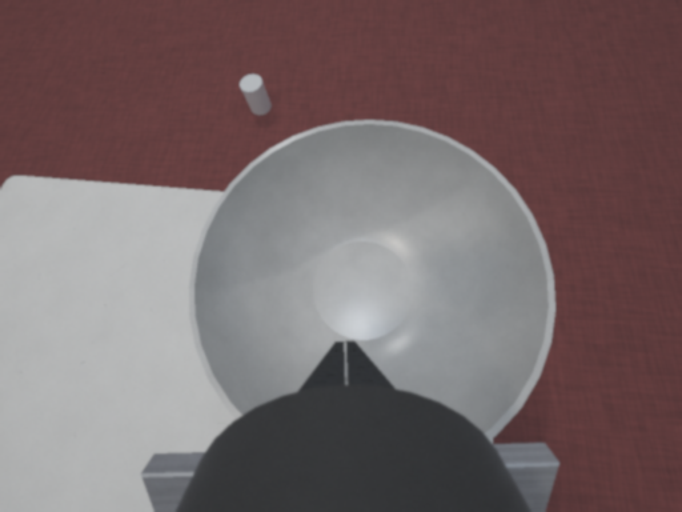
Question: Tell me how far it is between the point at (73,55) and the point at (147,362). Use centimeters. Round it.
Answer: ~37 centimeters

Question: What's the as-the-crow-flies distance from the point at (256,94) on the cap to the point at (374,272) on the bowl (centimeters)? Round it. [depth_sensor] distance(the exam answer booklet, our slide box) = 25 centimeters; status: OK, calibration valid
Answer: ~19 centimeters

